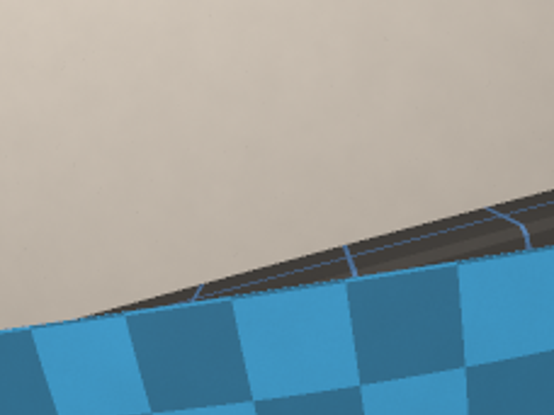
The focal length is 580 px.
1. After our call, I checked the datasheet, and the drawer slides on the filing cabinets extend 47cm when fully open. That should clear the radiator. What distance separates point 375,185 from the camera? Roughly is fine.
81cm
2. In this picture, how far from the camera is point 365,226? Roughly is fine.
82cm
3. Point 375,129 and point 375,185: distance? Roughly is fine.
8cm
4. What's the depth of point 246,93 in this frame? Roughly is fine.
80cm
